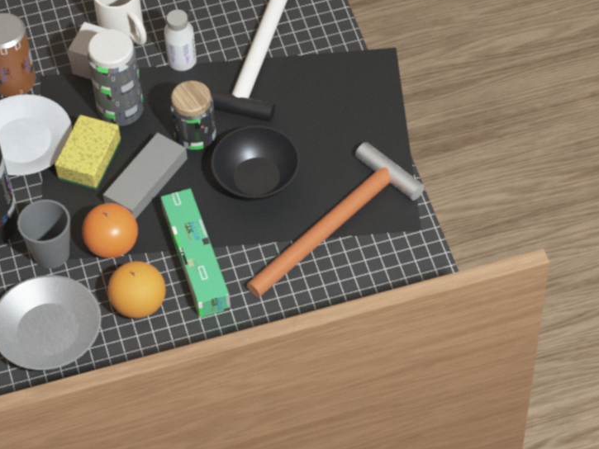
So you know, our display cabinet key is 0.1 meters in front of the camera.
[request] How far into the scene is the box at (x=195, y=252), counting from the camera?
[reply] 2.78 meters
